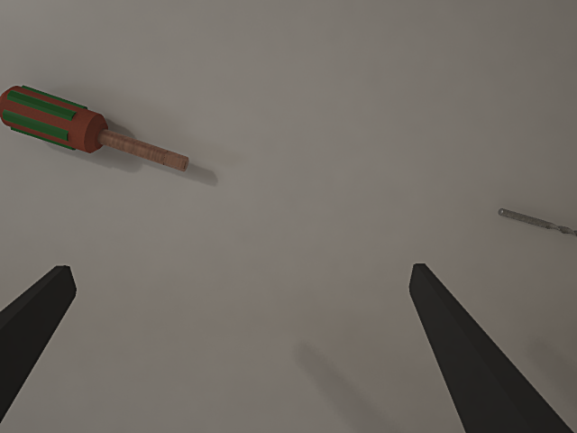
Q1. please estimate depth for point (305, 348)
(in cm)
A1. about 21.5 cm

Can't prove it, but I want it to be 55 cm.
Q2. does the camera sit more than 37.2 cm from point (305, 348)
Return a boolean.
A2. false

